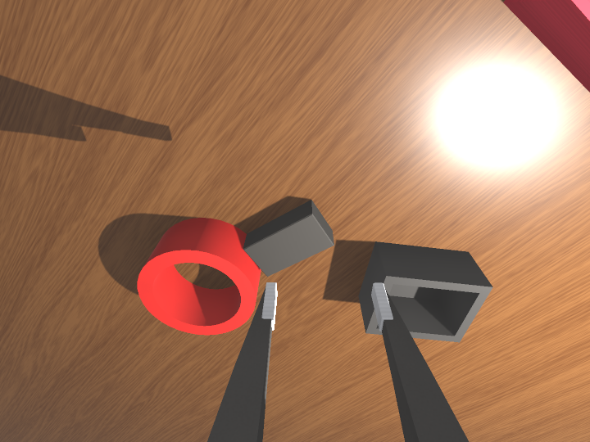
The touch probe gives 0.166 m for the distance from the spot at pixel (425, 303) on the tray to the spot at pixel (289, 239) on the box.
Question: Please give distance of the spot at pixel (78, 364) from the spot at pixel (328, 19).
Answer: 0.482 m

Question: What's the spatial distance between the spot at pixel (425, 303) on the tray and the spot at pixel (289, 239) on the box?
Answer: 0.166 m

